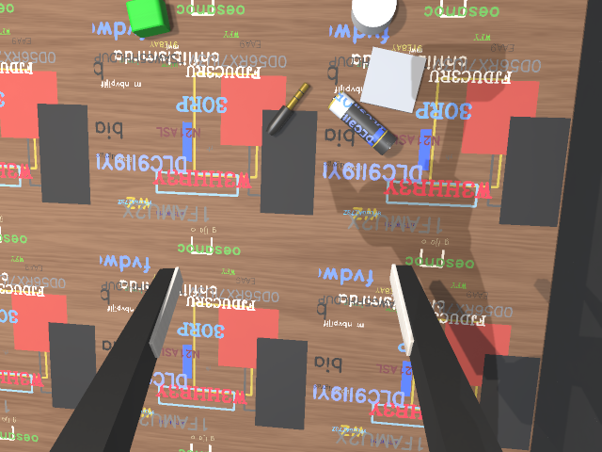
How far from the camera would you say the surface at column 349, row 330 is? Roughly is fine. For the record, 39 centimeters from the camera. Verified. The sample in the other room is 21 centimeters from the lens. 39 centimeters.
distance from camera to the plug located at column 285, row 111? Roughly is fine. 36 centimeters.
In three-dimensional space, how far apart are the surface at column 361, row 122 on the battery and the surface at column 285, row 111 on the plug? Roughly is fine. 7 centimeters
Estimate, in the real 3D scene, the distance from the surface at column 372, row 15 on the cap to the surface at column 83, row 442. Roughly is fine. It comes to 34 centimeters.
